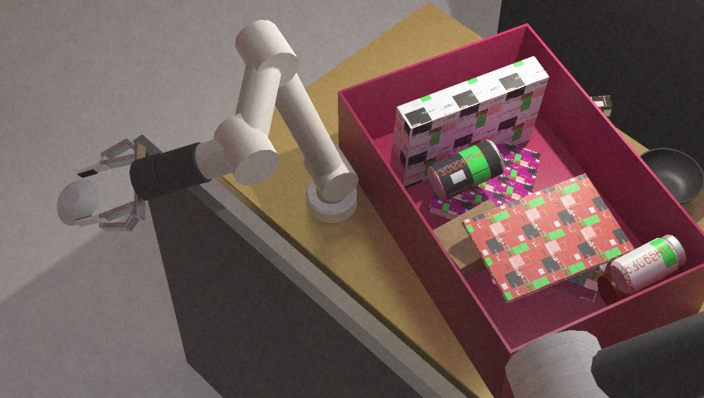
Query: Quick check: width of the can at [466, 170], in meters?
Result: 0.06
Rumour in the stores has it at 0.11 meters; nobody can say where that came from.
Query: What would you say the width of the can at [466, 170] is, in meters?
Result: 0.06
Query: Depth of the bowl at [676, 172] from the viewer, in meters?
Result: 2.1
